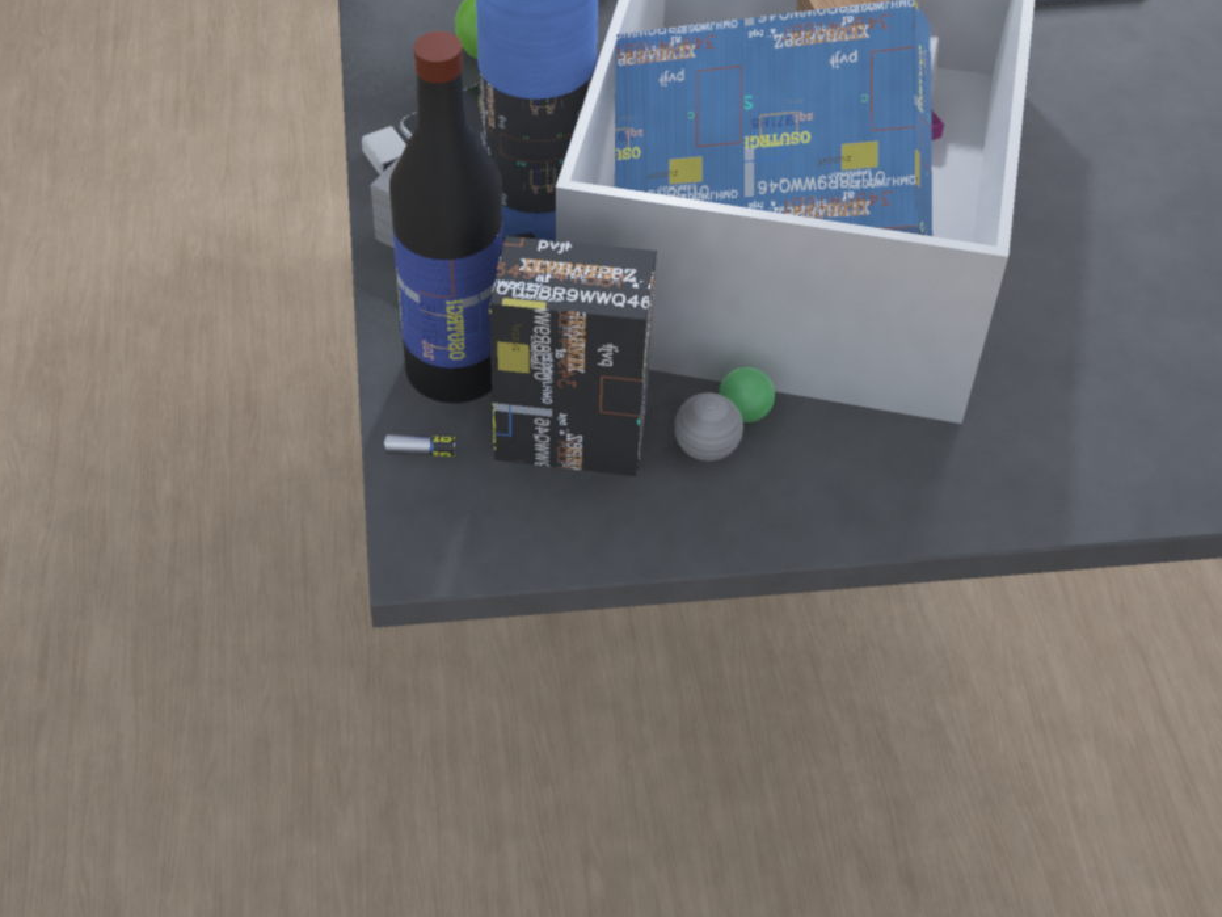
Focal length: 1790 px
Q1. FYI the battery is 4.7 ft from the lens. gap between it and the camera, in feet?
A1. 4.7

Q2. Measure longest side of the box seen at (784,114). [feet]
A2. 0.8

